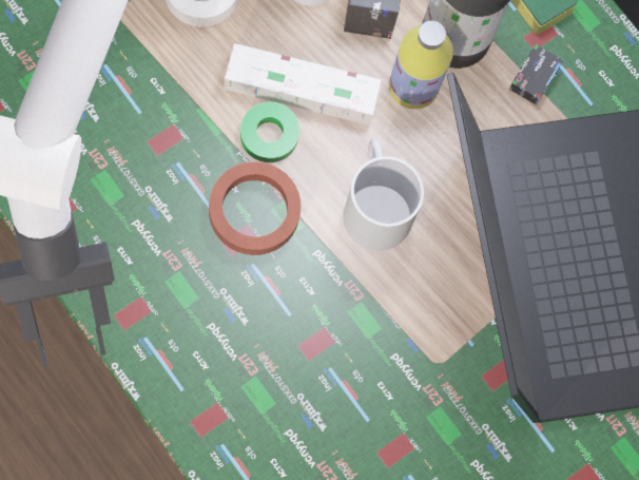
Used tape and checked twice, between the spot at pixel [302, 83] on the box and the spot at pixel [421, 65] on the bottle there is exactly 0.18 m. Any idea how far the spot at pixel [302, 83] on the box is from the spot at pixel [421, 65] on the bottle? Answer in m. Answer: 0.18 m
